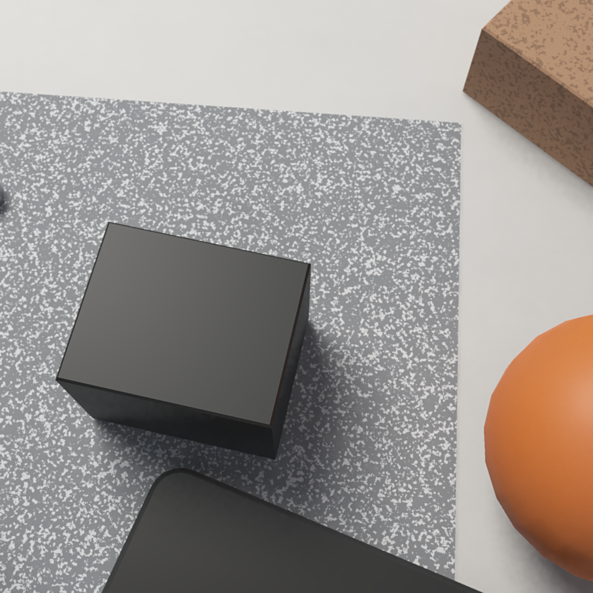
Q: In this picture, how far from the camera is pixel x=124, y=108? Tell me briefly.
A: 35.2 cm.
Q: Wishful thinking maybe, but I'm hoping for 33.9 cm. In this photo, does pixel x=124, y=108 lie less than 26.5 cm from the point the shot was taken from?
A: Nope
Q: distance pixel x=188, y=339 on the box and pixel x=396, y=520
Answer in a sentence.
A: My estimate is 9.7 cm.
